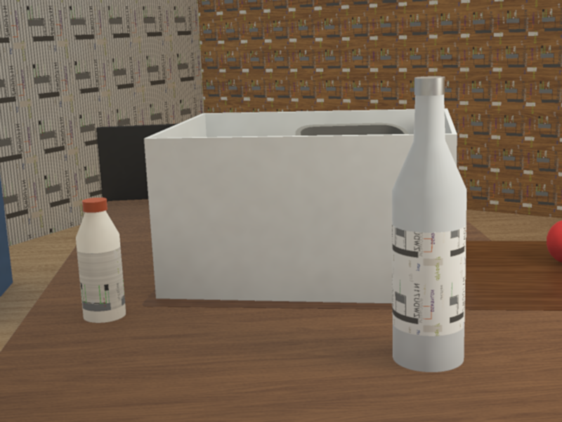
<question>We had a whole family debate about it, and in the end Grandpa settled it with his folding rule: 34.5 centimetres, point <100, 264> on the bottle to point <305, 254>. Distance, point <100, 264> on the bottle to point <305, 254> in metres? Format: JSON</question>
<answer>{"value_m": 0.345}</answer>
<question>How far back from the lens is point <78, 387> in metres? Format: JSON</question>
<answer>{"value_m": 1.084}</answer>
